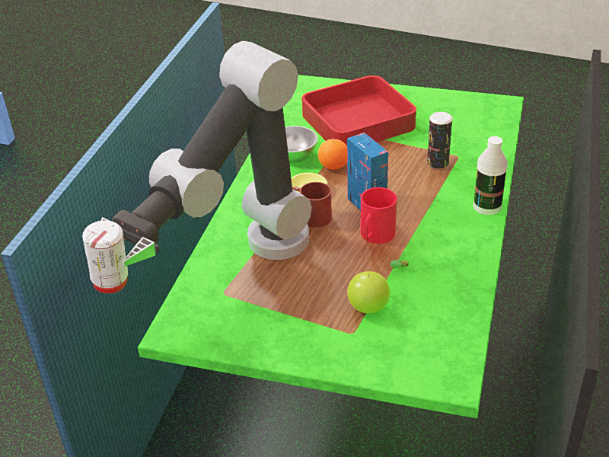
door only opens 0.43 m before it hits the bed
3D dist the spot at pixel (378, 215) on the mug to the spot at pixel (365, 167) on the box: 0.12 m
